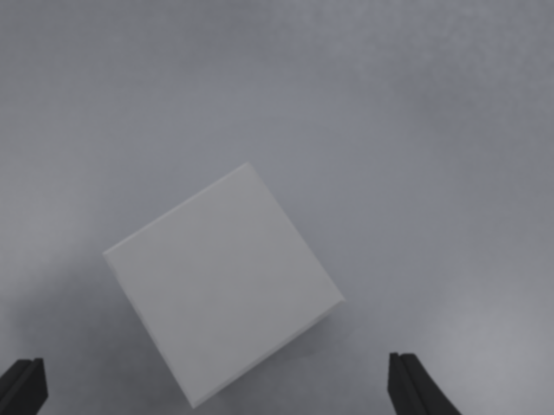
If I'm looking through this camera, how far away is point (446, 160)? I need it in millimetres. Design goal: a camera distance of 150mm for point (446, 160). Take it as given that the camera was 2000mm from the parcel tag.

138

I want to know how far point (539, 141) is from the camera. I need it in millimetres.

122

